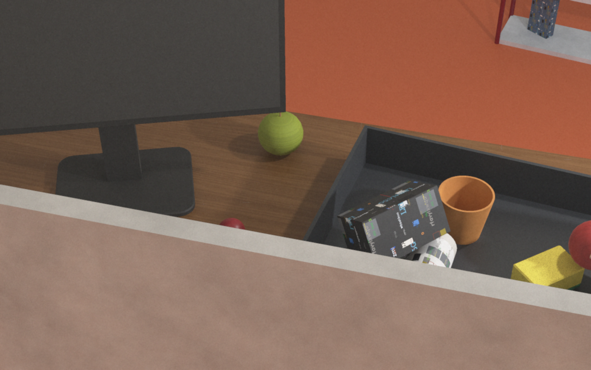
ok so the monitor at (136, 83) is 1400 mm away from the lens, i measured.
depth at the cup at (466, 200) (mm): 1441
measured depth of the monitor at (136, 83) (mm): 1400
